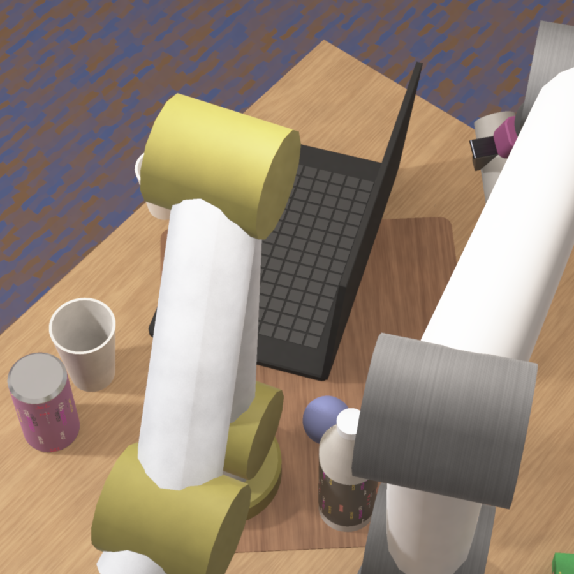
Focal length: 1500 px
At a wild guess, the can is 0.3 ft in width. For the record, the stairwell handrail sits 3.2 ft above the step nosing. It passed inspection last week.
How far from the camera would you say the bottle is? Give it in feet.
~5.2 ft

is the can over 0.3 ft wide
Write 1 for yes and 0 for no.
0

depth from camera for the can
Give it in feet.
~5.4 ft

